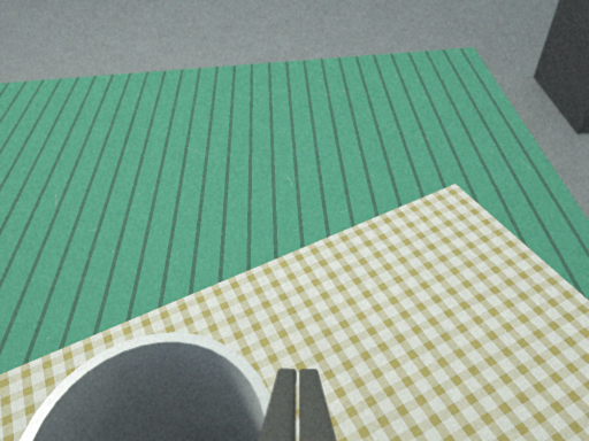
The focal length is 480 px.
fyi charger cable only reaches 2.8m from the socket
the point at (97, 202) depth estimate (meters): 0.318
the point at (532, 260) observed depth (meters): 0.265
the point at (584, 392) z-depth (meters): 0.213
